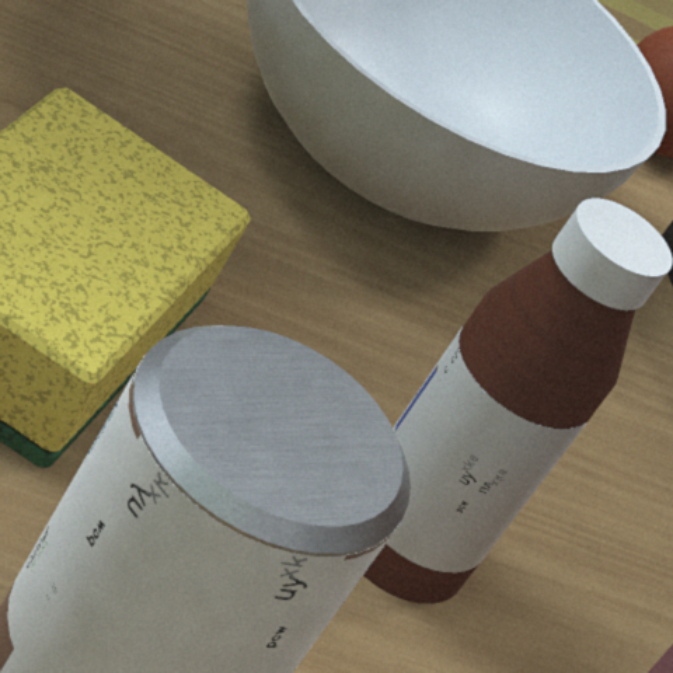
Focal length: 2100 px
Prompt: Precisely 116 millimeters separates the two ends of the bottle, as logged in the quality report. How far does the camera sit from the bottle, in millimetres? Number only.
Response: 491

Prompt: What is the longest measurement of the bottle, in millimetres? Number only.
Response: 116

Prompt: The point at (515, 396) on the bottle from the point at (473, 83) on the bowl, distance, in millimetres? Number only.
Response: 247

